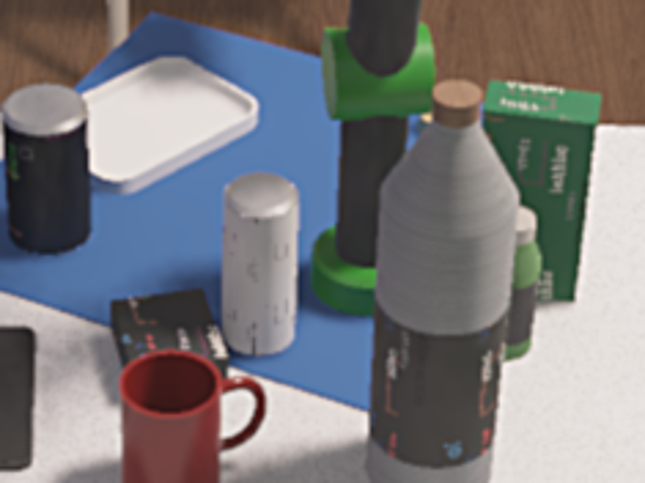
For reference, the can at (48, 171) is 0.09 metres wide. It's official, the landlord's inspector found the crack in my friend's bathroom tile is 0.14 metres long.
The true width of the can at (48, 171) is 0.09 metres.
